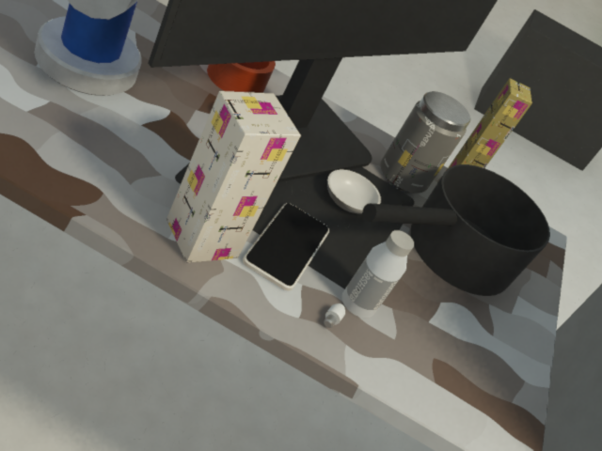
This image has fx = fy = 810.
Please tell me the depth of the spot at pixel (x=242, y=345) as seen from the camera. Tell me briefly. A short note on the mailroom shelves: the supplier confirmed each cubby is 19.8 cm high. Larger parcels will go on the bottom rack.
Depth: 169.9 cm.
